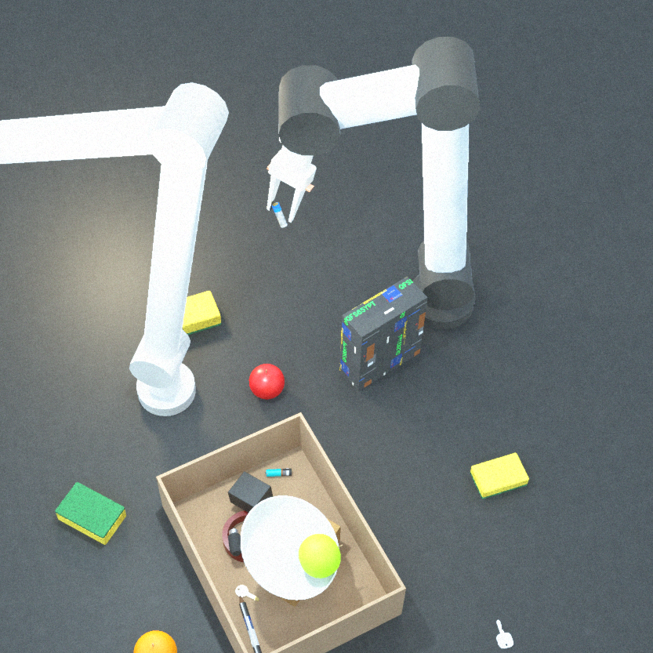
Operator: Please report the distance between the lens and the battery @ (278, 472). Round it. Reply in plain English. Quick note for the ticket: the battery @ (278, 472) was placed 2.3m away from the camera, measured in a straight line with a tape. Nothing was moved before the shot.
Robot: That's 2.3m.
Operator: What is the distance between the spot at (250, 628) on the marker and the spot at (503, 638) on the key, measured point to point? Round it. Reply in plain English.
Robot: I get 0.5m.
